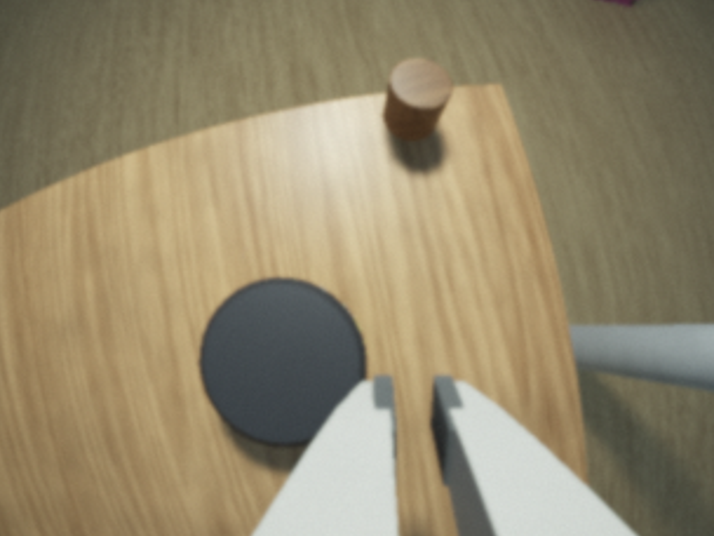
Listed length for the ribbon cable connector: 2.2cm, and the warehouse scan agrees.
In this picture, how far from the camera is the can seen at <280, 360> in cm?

18.2cm

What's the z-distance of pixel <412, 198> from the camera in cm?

23.2cm

